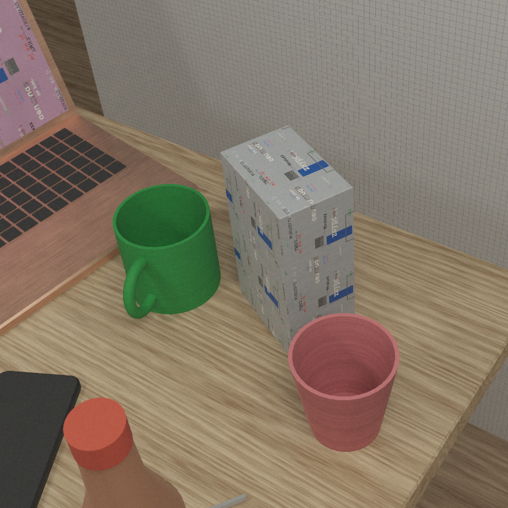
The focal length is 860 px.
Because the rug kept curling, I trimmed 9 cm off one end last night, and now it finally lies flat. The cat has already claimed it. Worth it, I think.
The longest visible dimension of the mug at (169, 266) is 12 cm.
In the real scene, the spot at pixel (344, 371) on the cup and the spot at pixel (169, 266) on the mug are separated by 17 cm, point to point.
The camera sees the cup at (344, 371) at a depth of 67 cm.
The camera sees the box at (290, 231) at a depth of 62 cm.
